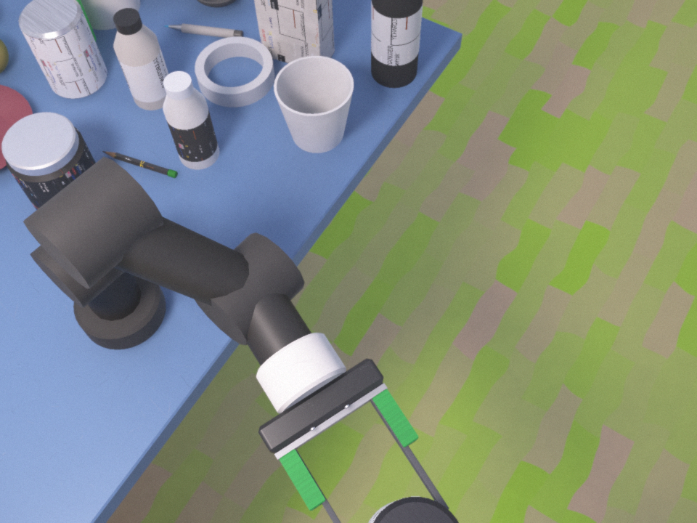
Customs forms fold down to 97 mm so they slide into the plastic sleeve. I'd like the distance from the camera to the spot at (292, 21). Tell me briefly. The depth of the spot at (292, 21) is 923 mm.
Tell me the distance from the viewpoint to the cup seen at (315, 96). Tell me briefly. The camera is separated from the cup seen at (315, 96) by 926 mm.
